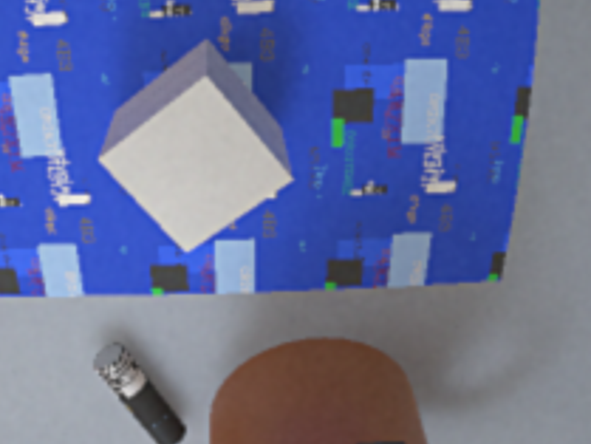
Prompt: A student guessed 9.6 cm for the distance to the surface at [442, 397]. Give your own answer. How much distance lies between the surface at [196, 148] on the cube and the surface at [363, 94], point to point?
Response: 6.2 cm

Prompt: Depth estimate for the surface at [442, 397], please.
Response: 30 cm

